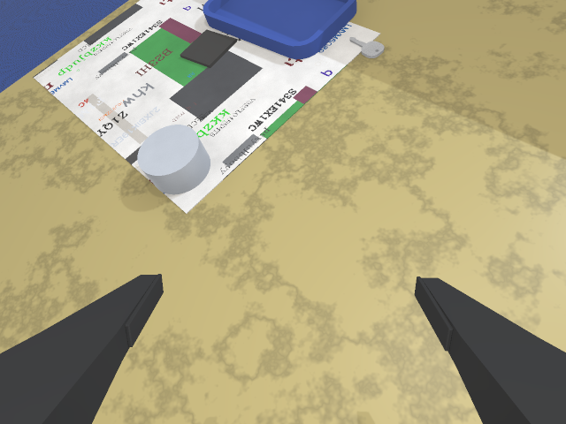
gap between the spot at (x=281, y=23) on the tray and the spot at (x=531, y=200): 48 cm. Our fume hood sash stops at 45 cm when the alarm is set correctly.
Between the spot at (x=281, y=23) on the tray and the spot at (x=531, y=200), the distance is 48 cm.
